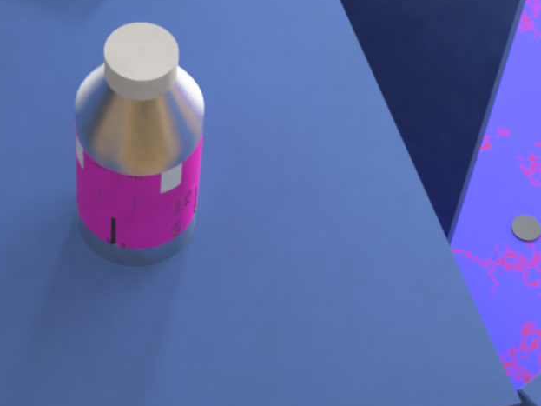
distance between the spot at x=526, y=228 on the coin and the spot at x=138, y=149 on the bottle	68cm
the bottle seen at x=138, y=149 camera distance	71.9cm
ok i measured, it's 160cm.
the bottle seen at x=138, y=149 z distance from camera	160cm
